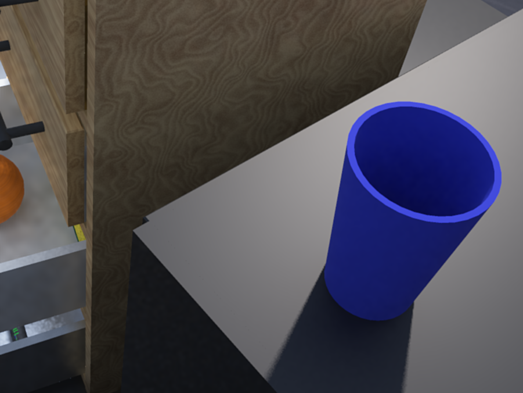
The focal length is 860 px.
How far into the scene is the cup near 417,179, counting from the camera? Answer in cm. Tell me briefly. 40.1 centimeters.
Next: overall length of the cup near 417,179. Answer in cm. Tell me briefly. Probably 10.2 centimeters.
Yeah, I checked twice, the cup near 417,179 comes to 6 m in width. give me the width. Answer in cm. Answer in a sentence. I think there's been a mix-up: it looks like 6 centimeters, not 6 m.
